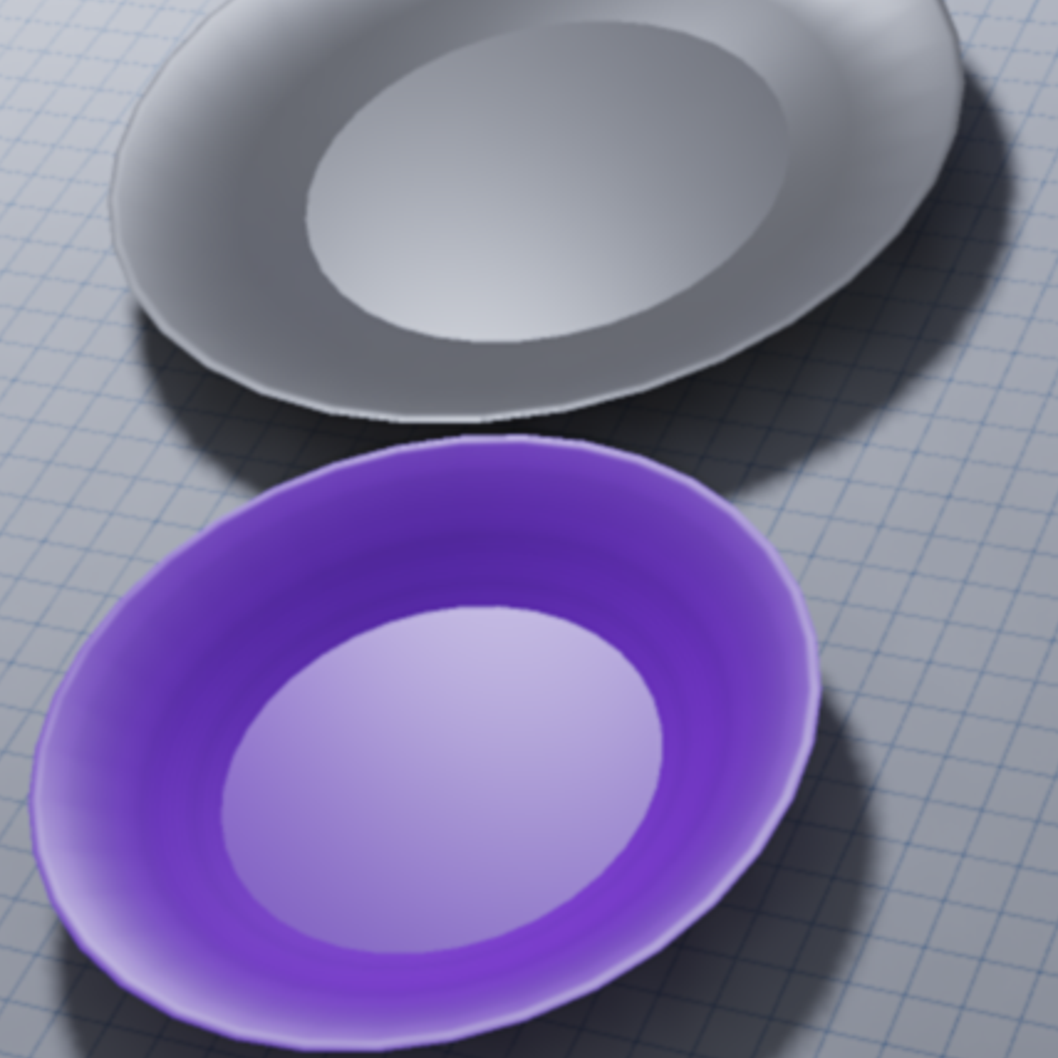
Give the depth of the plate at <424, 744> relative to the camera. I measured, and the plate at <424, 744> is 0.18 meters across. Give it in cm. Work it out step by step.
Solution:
True span: about 18.0 cm (given)
Opposite edges: (39, 872), (808, 615)
Span in pixels = sqrt((808 - 39)^2 + (872 - 615)^2) = 811 px
Focal length: about 3290 px
Distance = focal length * true span / span in pixels = 3290 * 18.0 / 811 = 73.0 cm
